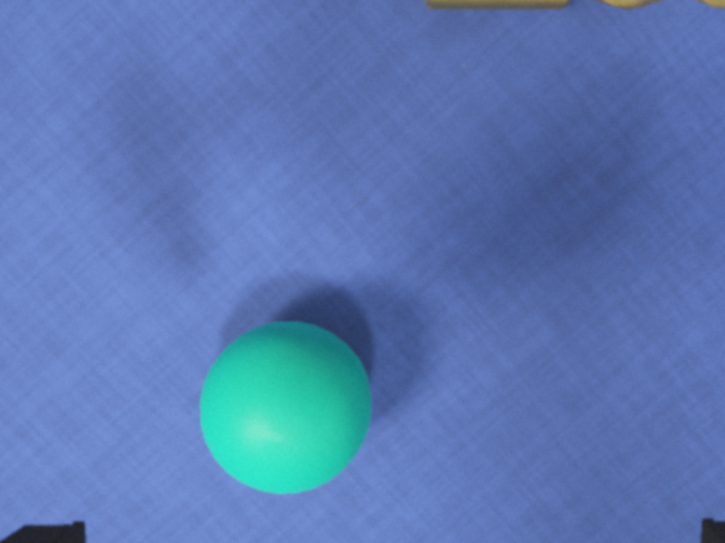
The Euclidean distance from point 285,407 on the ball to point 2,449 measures 92 mm.
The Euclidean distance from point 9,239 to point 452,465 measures 128 mm.
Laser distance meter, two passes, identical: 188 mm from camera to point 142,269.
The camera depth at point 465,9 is 173 mm.
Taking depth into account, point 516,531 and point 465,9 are 135 mm apart.
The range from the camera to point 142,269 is 188 mm.
